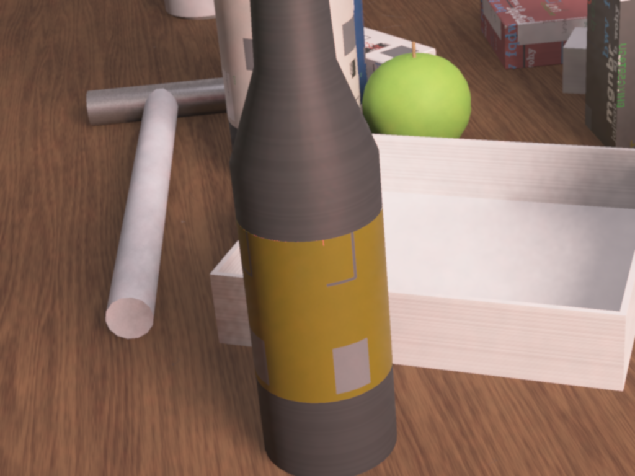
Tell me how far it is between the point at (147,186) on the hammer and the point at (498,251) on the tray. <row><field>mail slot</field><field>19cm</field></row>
That's roughly 22cm.
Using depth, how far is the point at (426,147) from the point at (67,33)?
About 53cm apart.
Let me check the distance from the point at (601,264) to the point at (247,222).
Close to 26cm.
